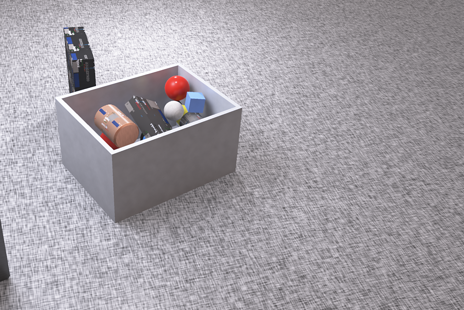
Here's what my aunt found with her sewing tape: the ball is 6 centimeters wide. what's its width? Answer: 6 centimeters
